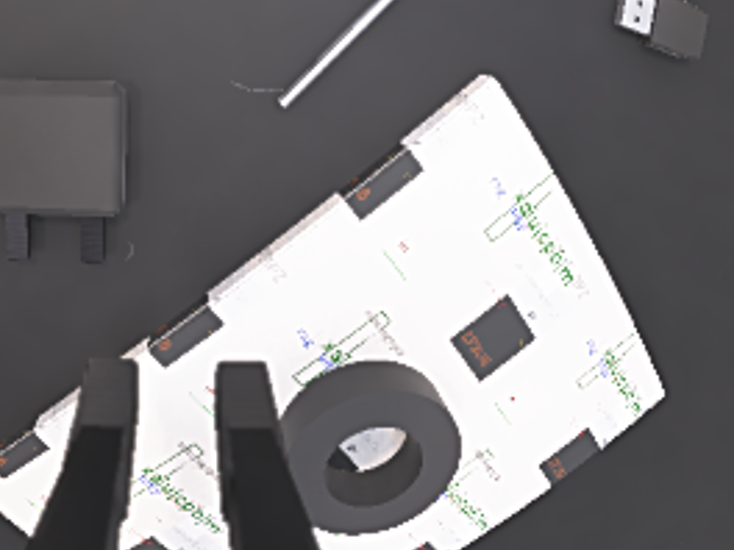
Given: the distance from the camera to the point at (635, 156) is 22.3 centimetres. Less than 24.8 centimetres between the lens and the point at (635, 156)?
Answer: yes
